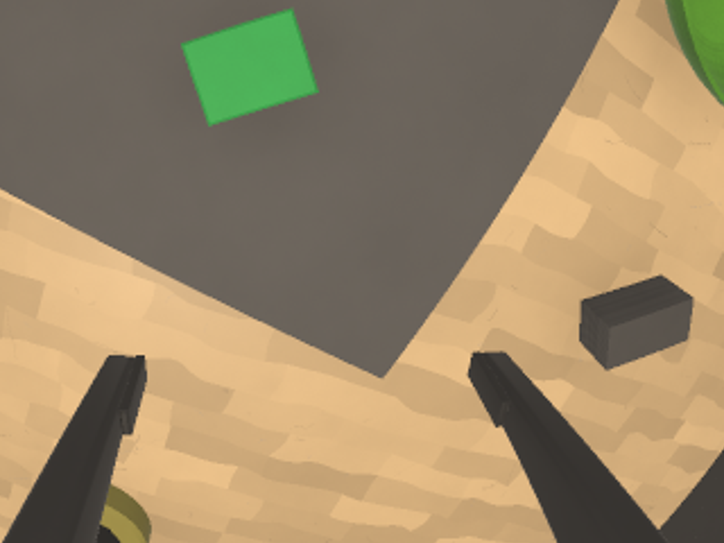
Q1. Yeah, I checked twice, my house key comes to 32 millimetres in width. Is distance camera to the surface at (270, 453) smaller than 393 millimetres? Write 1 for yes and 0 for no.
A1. 1

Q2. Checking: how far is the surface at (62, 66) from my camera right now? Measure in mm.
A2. ~212 millimetres.

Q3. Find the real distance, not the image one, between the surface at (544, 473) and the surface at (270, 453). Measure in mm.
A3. ~254 millimetres.

